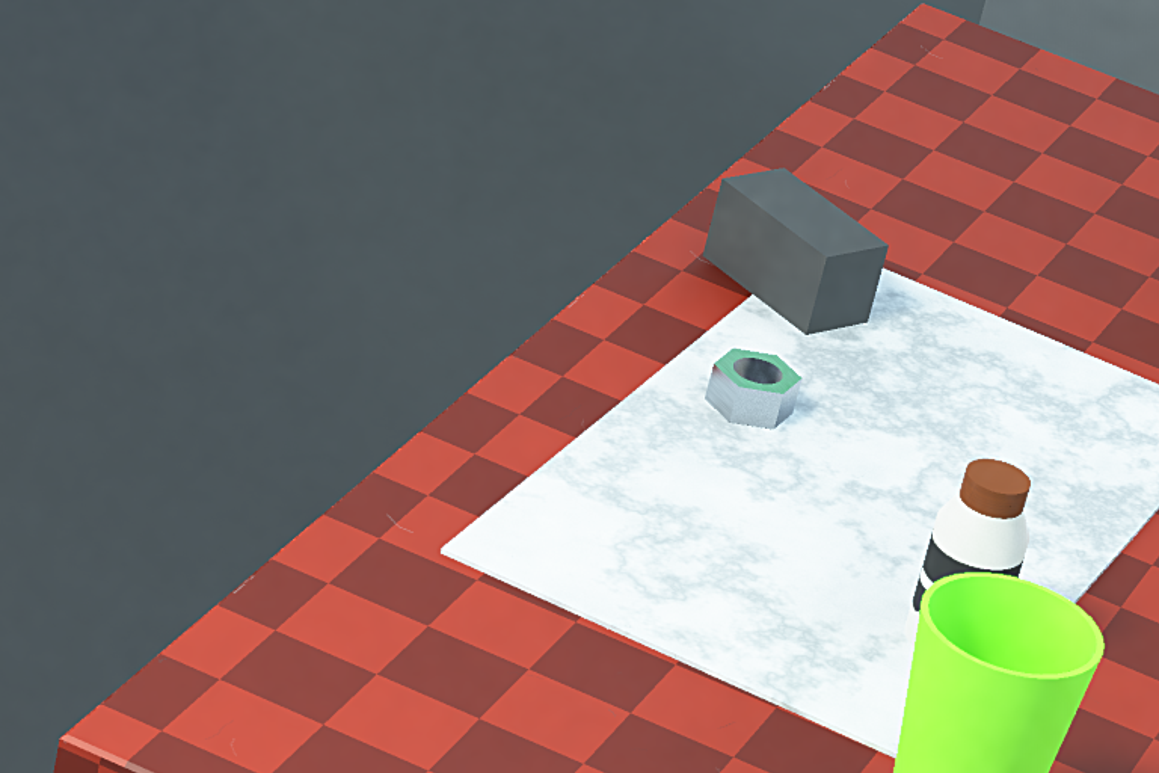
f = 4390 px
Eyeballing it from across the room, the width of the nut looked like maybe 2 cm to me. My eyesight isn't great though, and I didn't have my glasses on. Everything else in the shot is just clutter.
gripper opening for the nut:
4 cm
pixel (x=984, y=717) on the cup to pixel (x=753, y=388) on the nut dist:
37 cm
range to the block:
222 cm
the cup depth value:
179 cm
